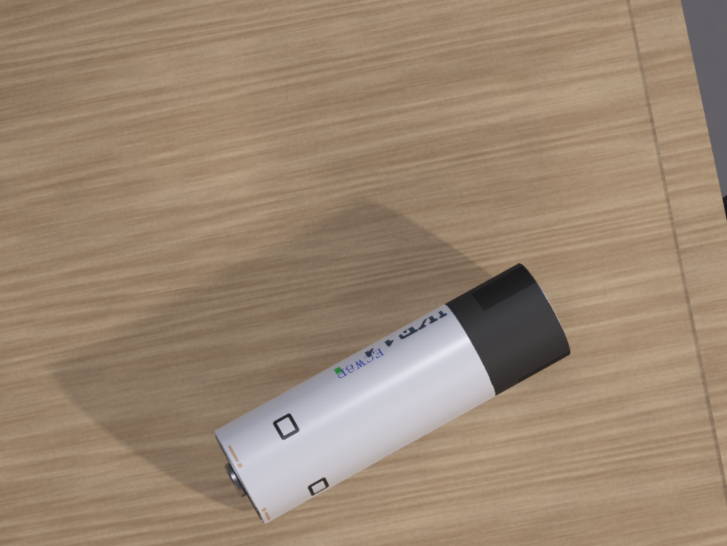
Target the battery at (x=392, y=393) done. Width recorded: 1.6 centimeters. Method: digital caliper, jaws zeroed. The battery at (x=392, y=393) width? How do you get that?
Actual span = 1.6 cm (as stated)
No estimate is needed, so the answer is 1.6 cm.
